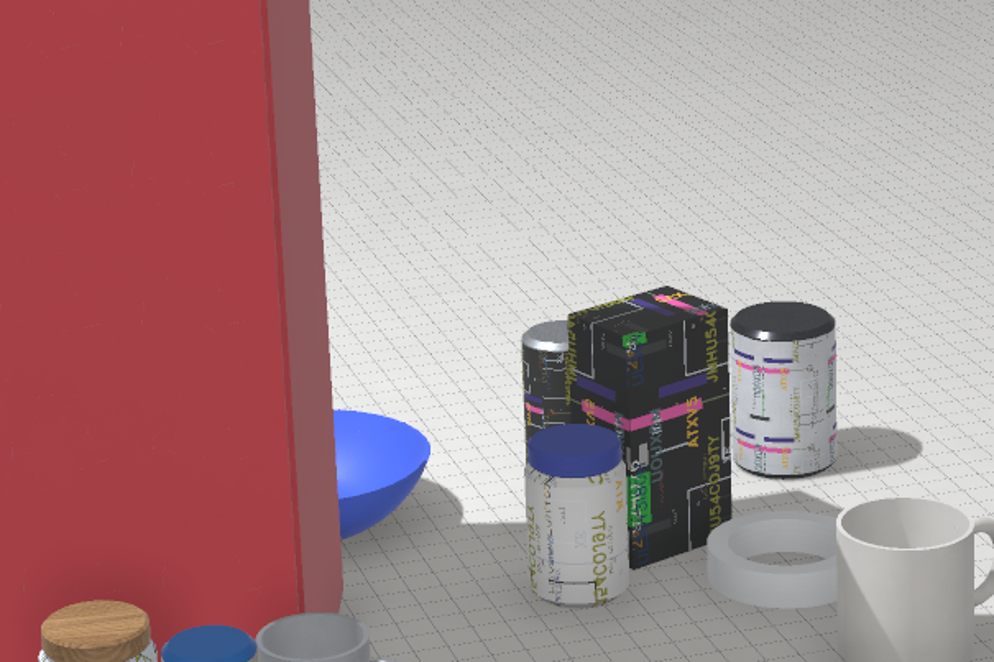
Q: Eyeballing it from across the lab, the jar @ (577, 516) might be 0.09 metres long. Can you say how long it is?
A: It measures roughly 0.12 metres.
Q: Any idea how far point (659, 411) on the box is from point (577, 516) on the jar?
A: Looks like 0.1 metres.
